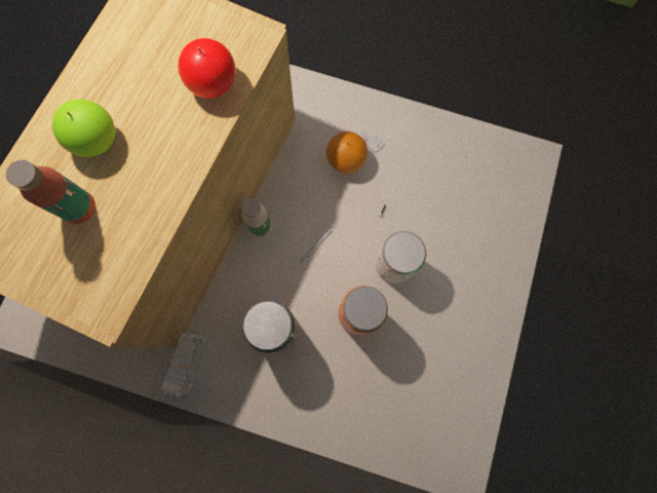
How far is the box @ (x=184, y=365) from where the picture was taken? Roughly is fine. Estimated at 76 cm.
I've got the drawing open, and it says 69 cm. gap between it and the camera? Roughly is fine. It's 69 cm.
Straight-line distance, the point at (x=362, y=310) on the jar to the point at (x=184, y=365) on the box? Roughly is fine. It comes to 28 cm.
